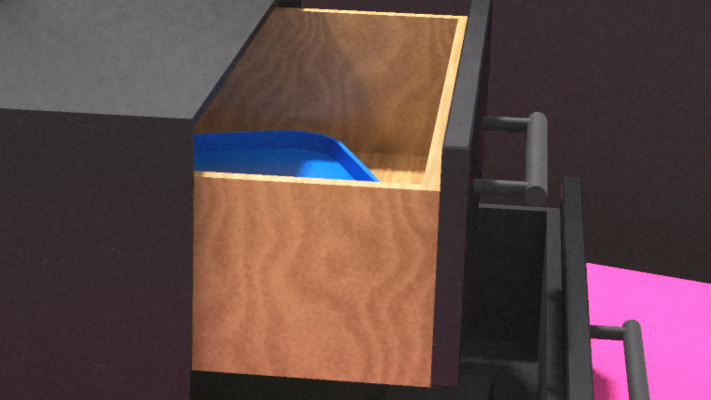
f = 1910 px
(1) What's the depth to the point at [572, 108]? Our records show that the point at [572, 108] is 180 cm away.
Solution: 180 cm
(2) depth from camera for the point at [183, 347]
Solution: 103.8 cm
